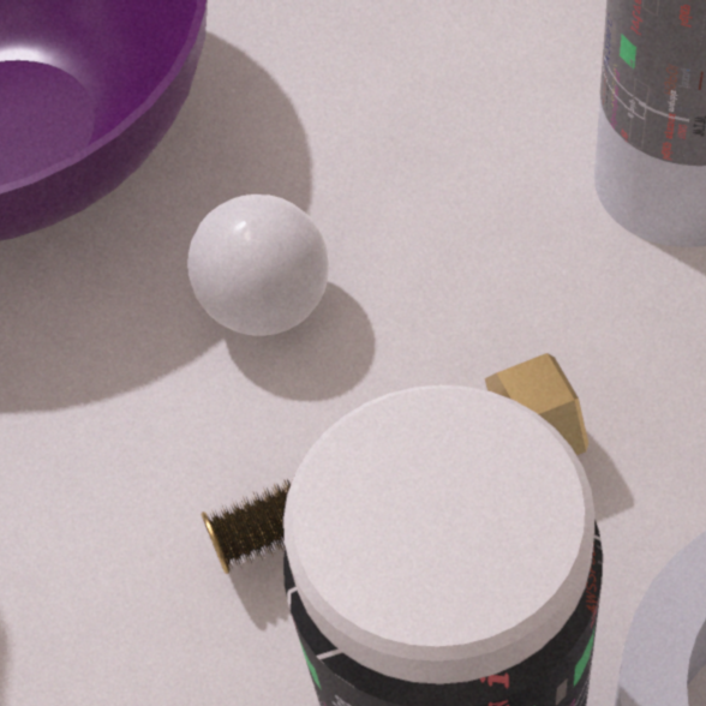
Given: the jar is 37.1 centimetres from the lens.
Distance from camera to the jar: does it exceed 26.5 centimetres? Yes.
